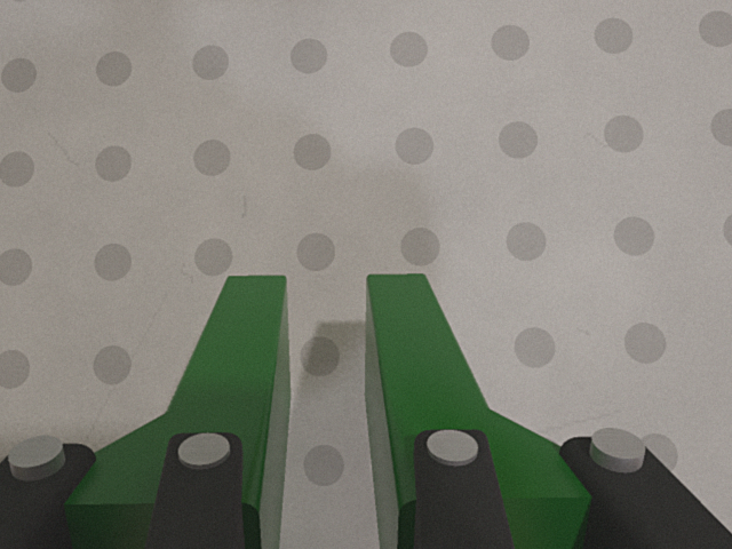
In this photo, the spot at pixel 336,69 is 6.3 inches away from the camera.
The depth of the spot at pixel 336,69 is 6.3 inches.
